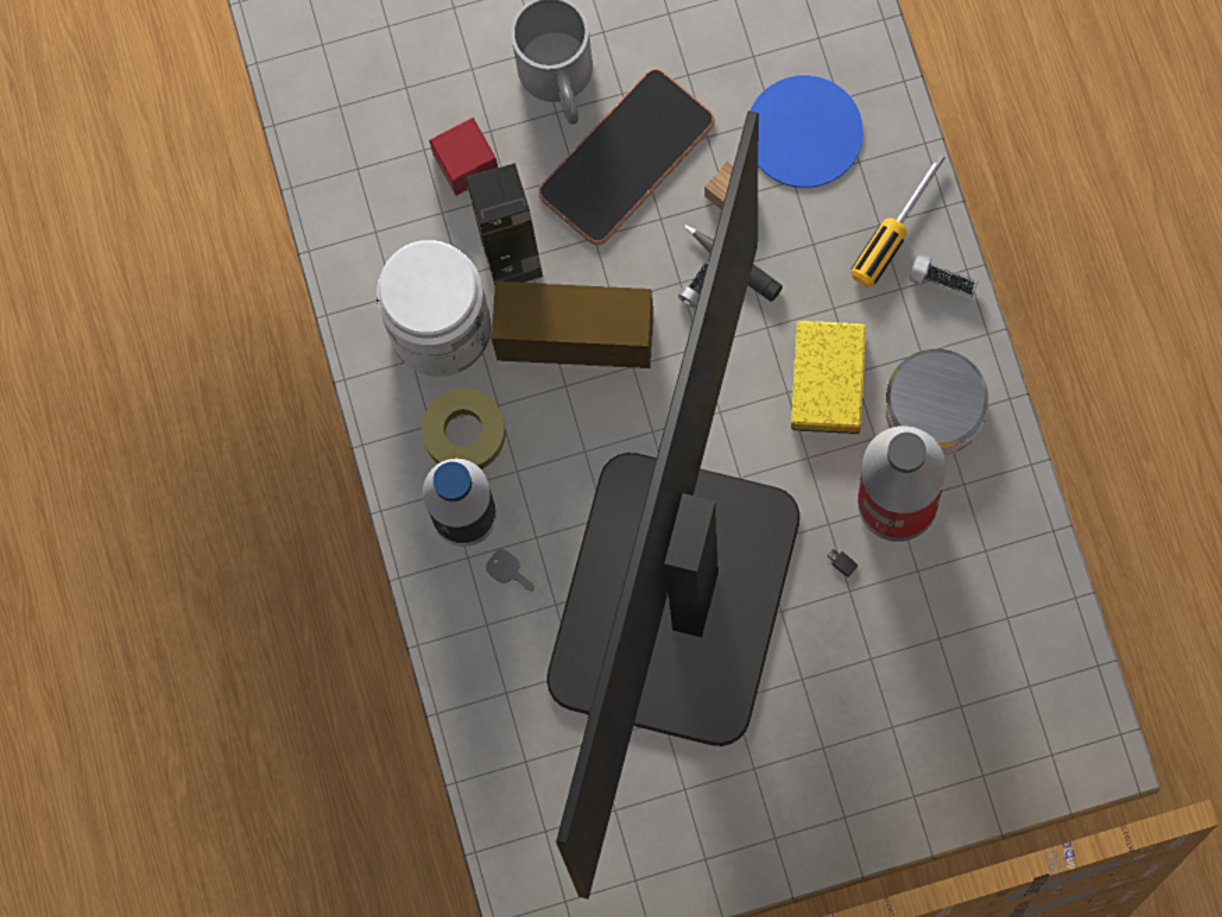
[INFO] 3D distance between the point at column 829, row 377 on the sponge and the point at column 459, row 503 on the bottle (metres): 0.33
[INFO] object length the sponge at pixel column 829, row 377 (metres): 0.09
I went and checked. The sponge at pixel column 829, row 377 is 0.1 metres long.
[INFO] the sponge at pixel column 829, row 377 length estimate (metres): 0.1
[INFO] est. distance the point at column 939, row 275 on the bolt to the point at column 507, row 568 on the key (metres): 0.47
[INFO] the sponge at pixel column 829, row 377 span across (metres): 0.06
